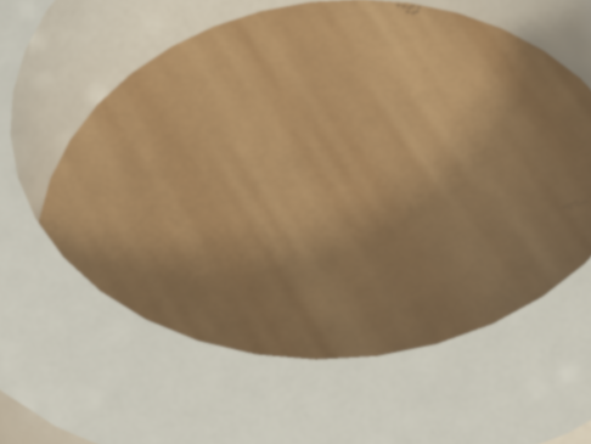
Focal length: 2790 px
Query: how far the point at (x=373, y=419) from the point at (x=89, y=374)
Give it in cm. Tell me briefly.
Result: Close to 3 cm.
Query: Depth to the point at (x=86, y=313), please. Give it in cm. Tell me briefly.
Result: Estimated at 31 cm.
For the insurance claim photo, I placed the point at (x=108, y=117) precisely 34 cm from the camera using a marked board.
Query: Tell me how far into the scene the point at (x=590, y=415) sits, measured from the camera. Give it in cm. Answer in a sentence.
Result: The depth is 28 cm.
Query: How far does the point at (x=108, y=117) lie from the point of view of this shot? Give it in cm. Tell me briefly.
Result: Depth: 34 cm.
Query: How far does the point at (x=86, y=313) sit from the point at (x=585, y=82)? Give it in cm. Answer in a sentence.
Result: It comes to 8 cm.
